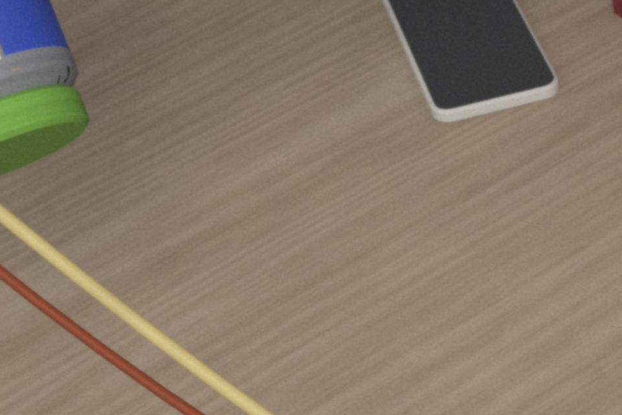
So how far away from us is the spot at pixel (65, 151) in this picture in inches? Estimated at 46.5 inches.
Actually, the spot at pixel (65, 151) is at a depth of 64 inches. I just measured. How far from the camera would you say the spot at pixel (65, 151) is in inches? Depth: 64 inches.
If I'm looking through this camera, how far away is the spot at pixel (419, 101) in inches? 63.1 inches.
